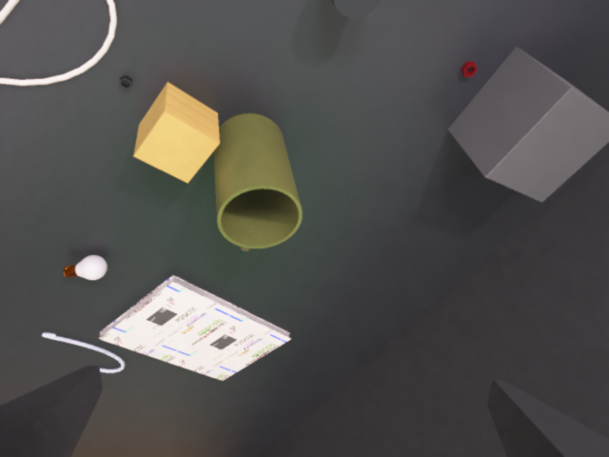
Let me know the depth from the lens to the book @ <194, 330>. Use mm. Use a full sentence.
The camera sees the book @ <194, 330> at a depth of 638 mm.
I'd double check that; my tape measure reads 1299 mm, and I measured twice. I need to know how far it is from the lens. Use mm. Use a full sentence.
The scene depth at the book @ <194, 330> is 1299 mm.
